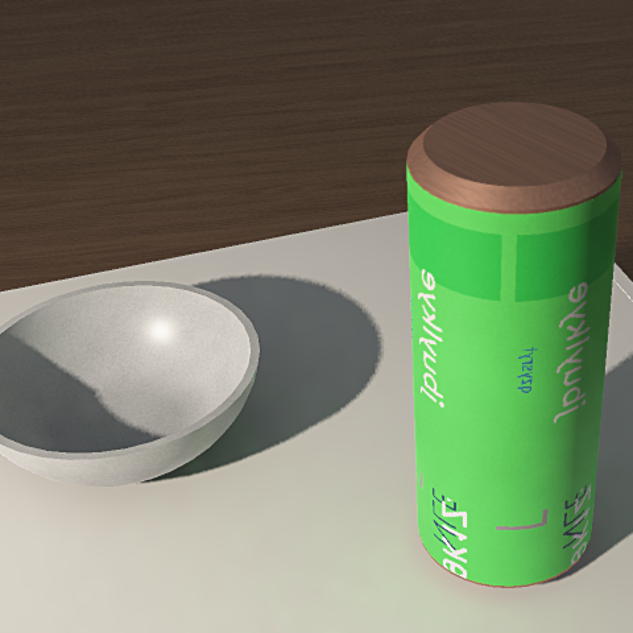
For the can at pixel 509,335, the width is 0.051 metres.
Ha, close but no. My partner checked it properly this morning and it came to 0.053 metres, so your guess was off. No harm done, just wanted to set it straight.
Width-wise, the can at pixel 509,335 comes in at 0.053 metres.
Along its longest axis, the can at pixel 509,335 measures 0.144 metres.
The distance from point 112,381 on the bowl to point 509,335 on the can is 0.197 metres.
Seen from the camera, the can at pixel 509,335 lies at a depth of 0.316 metres.
